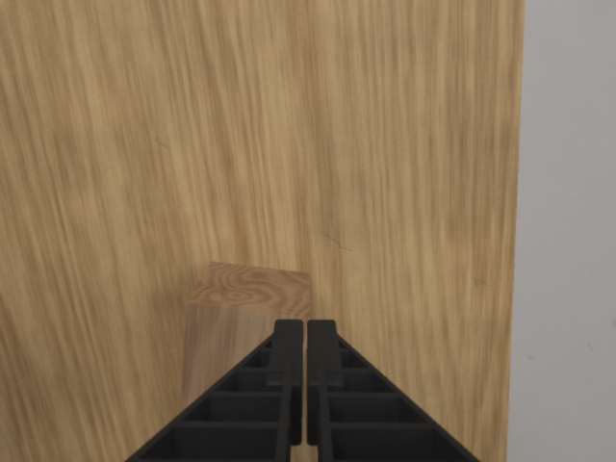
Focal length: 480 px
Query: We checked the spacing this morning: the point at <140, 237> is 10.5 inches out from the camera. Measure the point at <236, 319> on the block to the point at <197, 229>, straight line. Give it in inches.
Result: 2.7 inches
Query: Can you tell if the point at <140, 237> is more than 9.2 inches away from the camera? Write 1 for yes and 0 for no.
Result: 1
